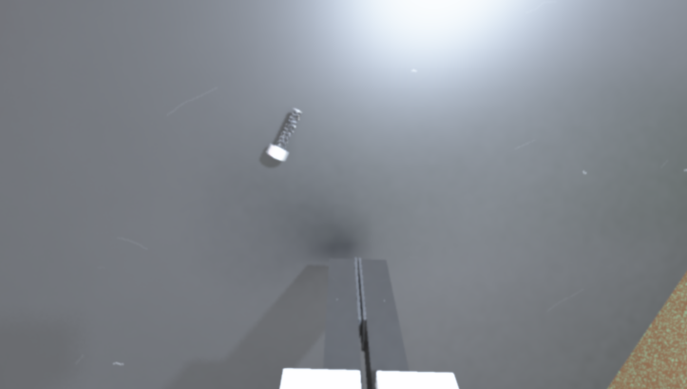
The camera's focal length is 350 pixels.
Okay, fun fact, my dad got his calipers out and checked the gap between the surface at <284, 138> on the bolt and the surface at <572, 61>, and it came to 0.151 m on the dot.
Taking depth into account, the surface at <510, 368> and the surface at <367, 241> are 0.123 m apart.
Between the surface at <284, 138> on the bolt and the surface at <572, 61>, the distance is 0.151 m.
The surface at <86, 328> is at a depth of 0.167 m.
